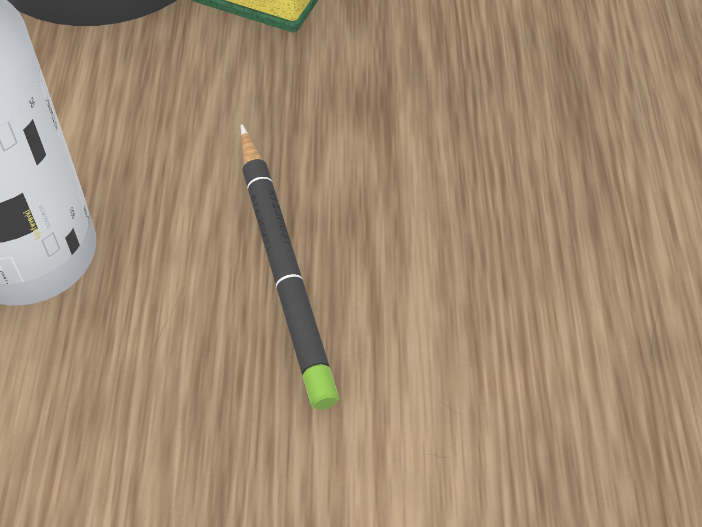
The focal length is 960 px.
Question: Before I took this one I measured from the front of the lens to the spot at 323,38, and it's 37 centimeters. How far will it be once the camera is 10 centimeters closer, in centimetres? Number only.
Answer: 27

